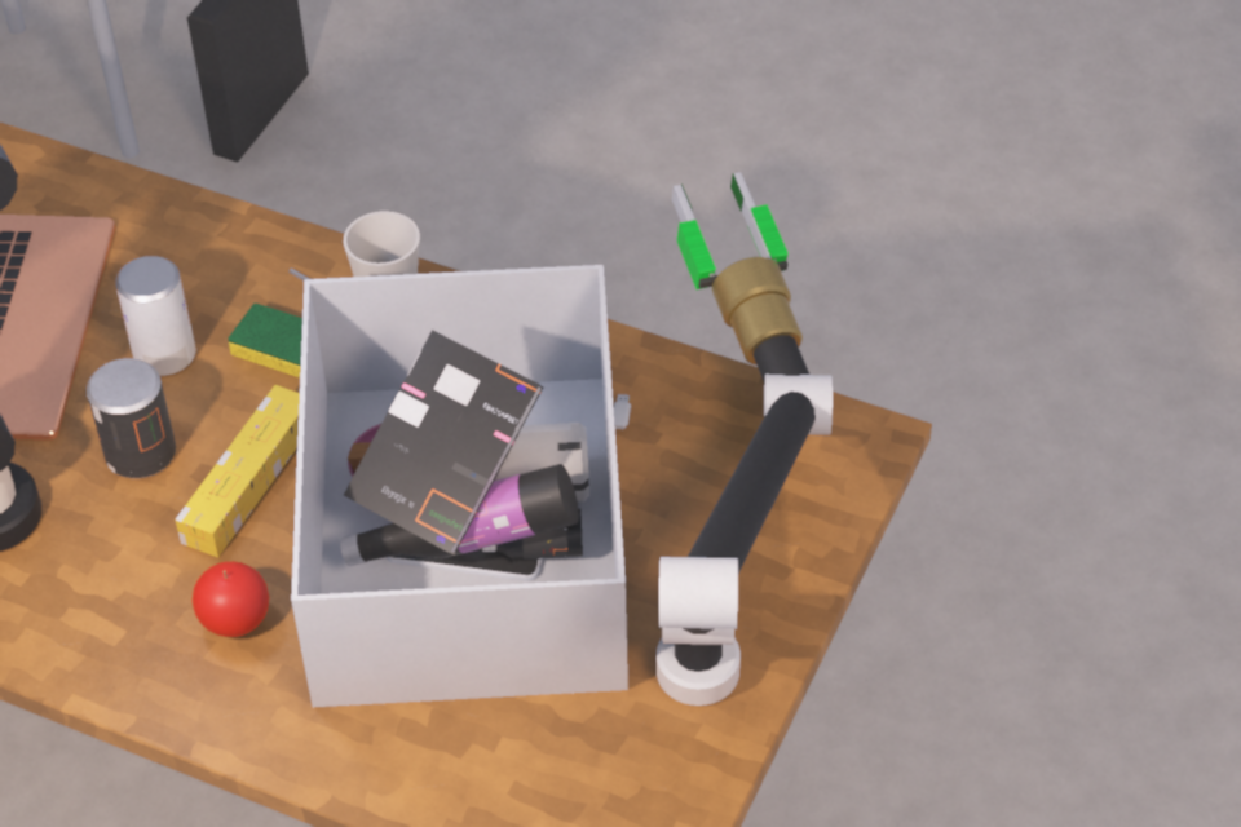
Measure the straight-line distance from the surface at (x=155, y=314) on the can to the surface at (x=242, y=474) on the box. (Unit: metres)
About 0.2 m.
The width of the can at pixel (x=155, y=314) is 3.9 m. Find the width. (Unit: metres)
I think there's been a mix-up: it looks like 0.06 m, not 3.9 m.
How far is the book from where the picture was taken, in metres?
About 2.37 m.
